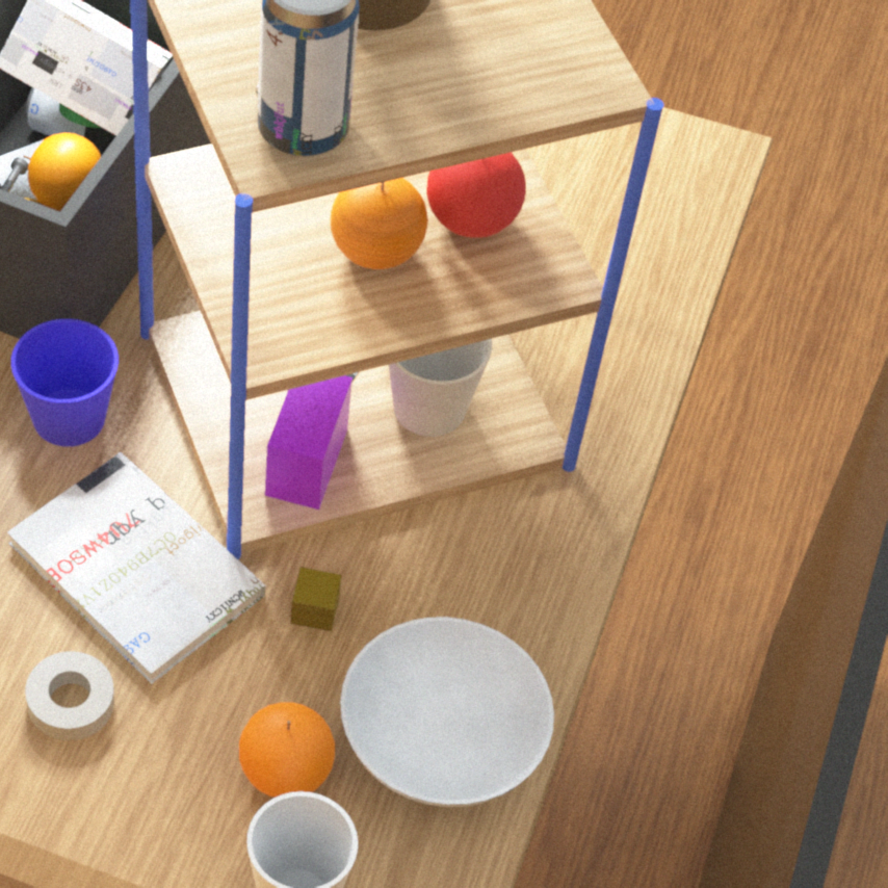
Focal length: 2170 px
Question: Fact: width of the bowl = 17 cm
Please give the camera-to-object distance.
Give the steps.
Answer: Physical size ≈ 17.0 cm (from the question)
Endpoints: (341, 712), (552, 712)
Size in the image = 552 - 341 = 211 px
Depth = focal length × physical size / size in the image = 2170 × 17.0 / 211 = 174.8 cm
